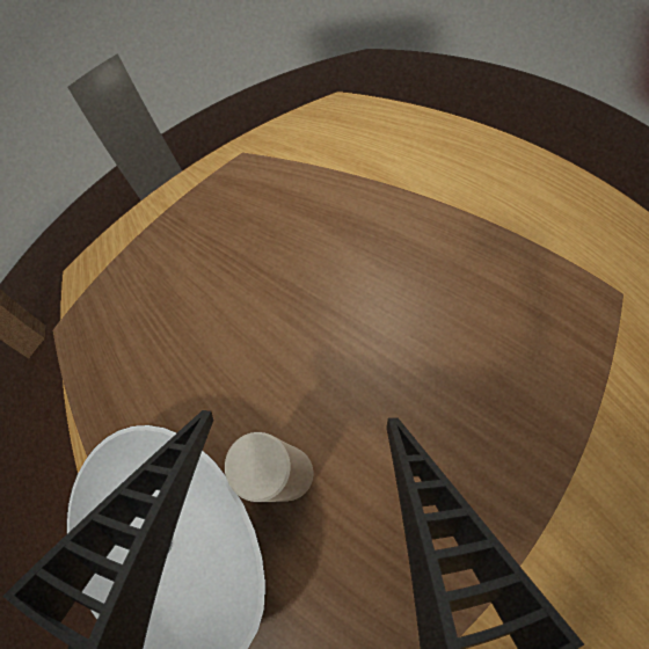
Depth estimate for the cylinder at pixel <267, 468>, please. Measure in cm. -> Approx. 12.4 cm
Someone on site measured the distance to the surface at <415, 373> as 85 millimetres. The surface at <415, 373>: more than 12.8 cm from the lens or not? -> No
